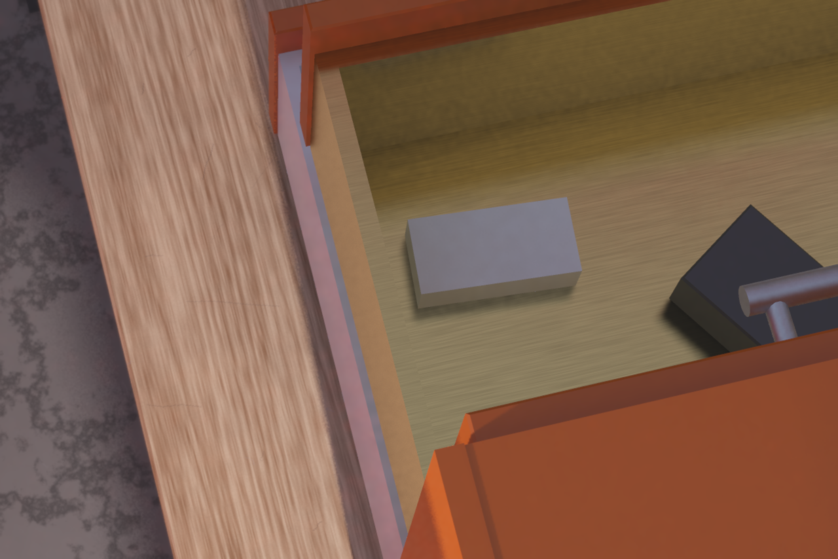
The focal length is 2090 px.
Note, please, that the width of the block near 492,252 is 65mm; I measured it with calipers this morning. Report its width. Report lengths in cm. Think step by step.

Real span ≈ 6.5 cm, as given
No estimate is needed, so the answer is 6.5 cm.
